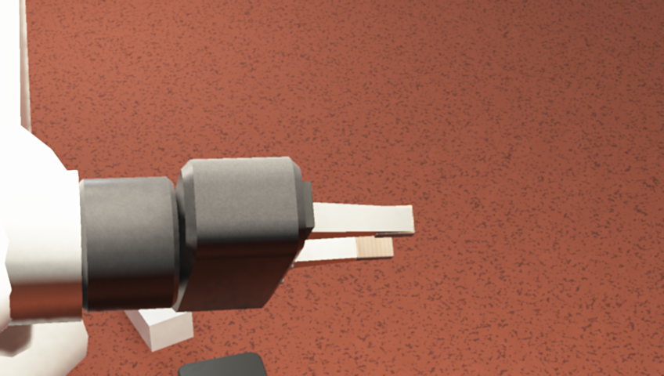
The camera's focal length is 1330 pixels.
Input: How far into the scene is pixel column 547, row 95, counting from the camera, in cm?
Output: I'd estimate 158.3 cm.
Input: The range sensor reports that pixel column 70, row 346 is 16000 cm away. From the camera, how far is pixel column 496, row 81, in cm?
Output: Estimated at 161.1 cm.
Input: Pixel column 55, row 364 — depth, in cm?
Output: Maybe 101.9 cm.
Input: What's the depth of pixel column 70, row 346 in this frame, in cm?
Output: I think there's been a mix-up: it looks like 103.2 cm, not 16000 cm.
